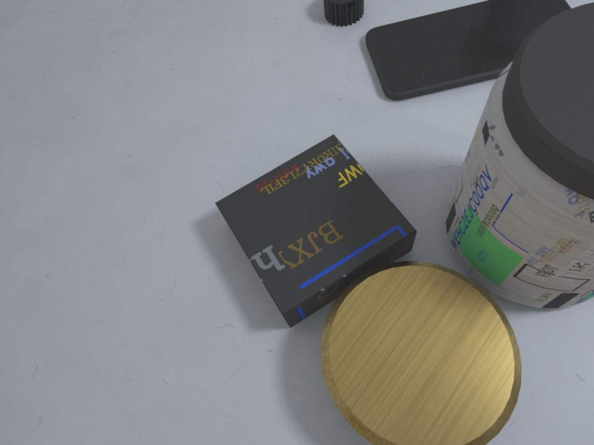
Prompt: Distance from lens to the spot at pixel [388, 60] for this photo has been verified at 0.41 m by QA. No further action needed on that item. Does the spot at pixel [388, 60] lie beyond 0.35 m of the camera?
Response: yes

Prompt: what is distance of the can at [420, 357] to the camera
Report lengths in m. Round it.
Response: The camera is 0.25 m from the can at [420, 357].

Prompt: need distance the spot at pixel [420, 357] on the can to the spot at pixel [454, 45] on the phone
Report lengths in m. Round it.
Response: I get 0.3 m.

